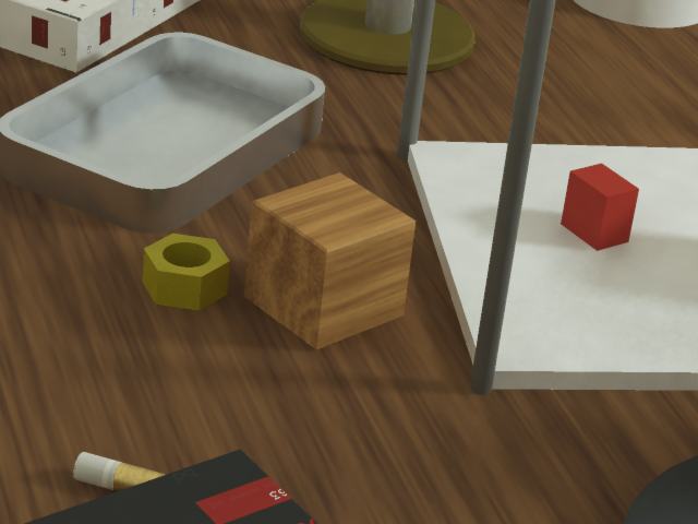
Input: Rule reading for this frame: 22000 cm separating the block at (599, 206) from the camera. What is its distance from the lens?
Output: About 85.7 cm, going by the photo. Is 22000 cm a typo?
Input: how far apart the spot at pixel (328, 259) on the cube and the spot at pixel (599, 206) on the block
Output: Somewhere around 15.2 cm.
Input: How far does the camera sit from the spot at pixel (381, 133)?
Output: Looks like 96.4 cm.
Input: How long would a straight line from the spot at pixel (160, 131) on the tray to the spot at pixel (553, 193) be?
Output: It's about 19.4 cm.
